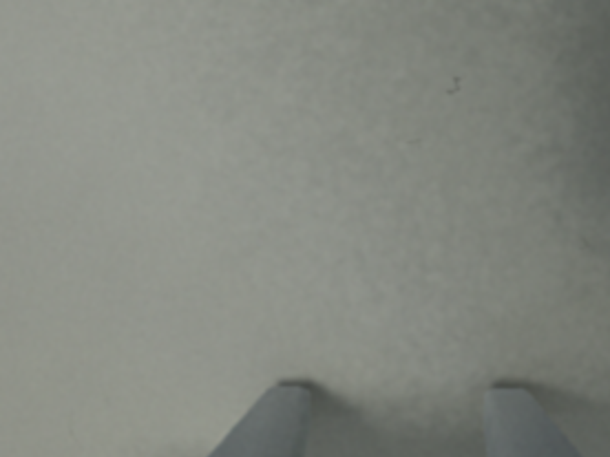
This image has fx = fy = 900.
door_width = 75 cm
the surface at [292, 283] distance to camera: 14 cm
